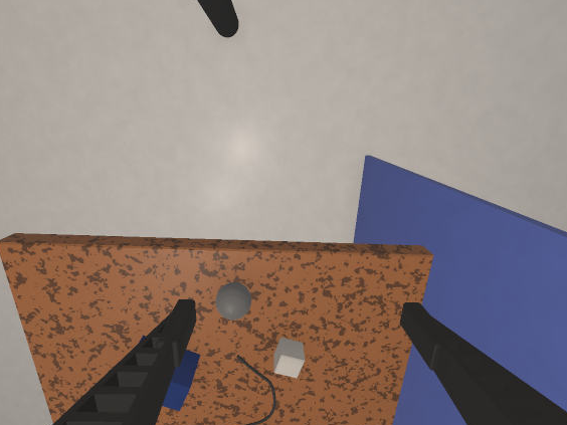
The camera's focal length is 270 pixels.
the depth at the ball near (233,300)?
Approximately 30.4 centimetres.
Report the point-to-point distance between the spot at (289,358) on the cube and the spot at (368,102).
Approximately 103.9 centimetres.
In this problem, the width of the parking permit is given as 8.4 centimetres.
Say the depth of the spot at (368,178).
Approximately 113.1 centimetres.
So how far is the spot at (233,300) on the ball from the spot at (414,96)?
Approximately 113.6 centimetres.
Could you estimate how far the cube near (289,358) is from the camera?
Approximately 34.4 centimetres.
